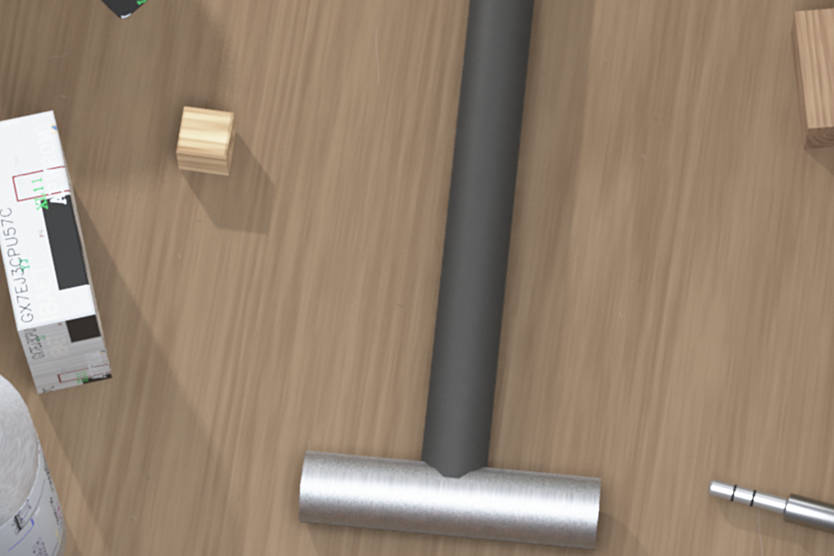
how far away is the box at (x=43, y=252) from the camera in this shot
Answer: ~1.53 m.
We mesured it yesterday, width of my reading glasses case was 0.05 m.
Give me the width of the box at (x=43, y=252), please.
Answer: ~0.03 m.
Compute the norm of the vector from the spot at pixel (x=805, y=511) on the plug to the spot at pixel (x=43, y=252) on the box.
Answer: ~0.3 m.
